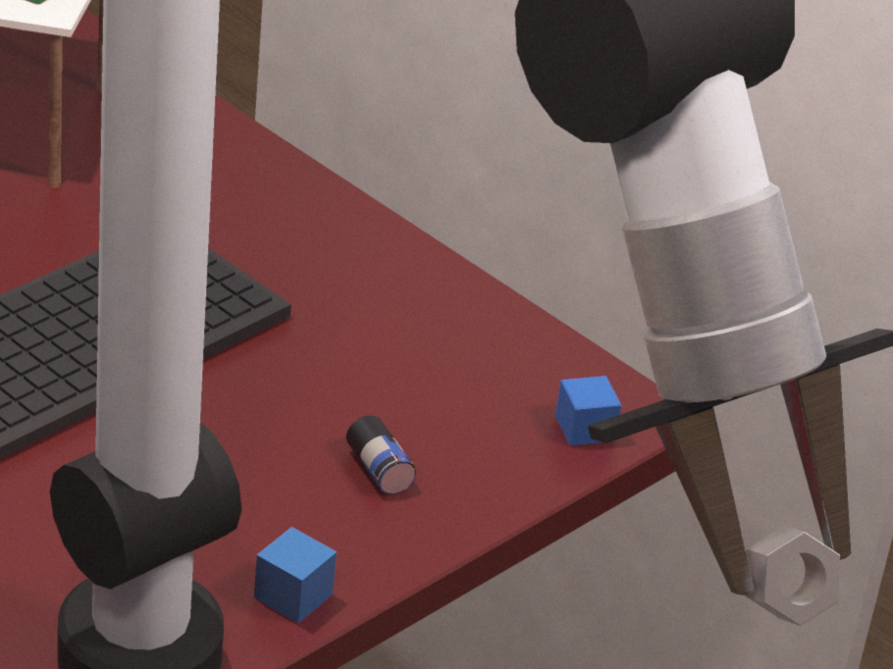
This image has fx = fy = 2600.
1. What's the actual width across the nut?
4 centimetres
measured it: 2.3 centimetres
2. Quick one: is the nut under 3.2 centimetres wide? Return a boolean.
true
